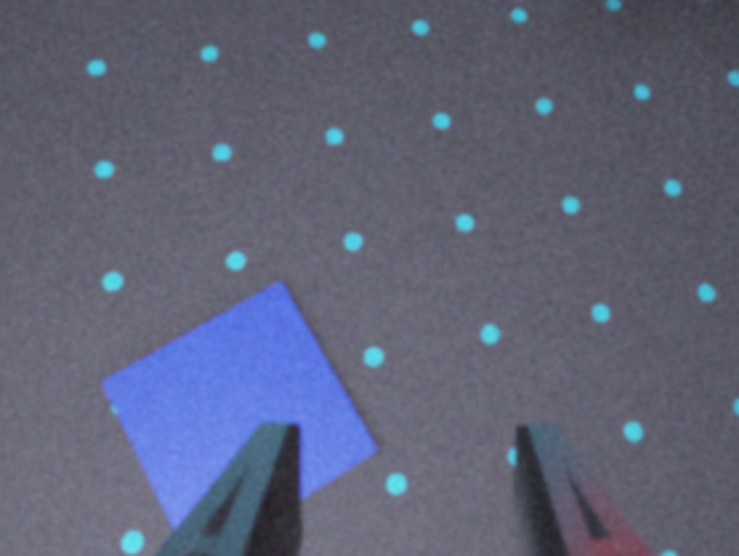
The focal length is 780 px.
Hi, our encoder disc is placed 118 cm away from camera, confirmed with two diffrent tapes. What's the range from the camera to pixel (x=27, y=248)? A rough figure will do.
37 cm

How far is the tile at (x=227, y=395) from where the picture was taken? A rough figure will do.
36 cm

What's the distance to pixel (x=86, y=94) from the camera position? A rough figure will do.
39 cm

